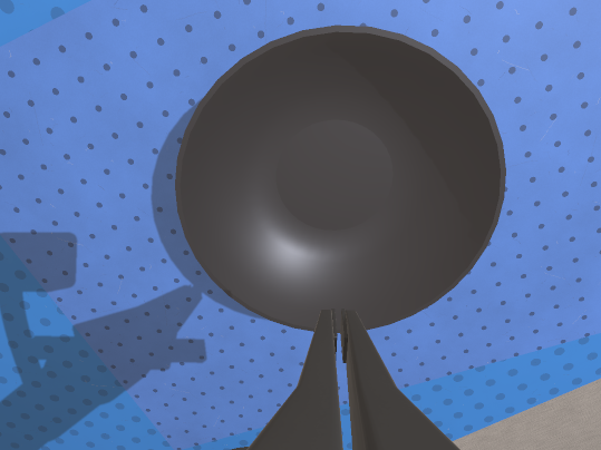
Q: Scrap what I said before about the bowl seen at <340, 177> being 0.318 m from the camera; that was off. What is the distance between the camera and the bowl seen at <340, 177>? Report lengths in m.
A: 0.272 m.
